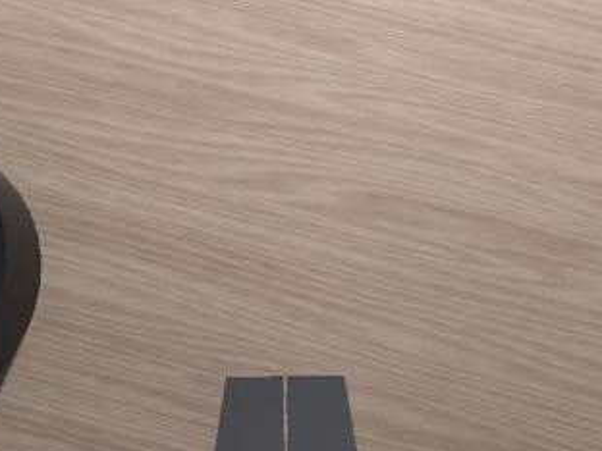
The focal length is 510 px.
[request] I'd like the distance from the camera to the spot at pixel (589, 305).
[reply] 18.5 cm
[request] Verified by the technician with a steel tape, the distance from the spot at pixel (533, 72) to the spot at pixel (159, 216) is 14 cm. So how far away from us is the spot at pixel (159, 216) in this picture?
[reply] 17.1 cm
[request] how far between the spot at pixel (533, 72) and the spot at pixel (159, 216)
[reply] 14 cm
